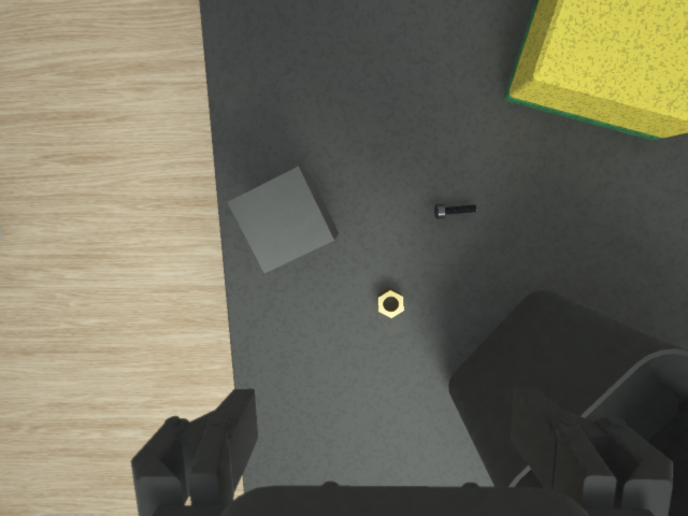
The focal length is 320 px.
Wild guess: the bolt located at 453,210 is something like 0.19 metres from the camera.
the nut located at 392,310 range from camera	0.214 metres
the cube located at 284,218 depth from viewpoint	0.17 metres
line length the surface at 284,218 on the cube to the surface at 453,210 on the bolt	0.104 metres
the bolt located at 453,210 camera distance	0.201 metres
